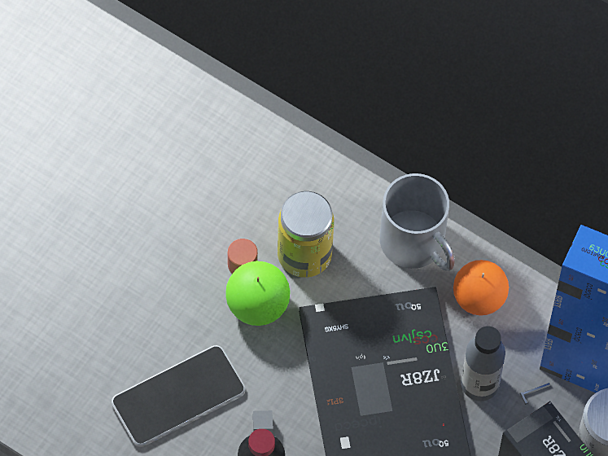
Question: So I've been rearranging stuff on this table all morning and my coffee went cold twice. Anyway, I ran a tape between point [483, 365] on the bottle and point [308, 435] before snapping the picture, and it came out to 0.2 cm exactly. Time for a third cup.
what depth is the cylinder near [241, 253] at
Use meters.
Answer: ~4 m.

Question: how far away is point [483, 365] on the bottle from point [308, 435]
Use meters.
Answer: I think there's been a mix-up: it looks like 0.2 m, not 0.2 cm.

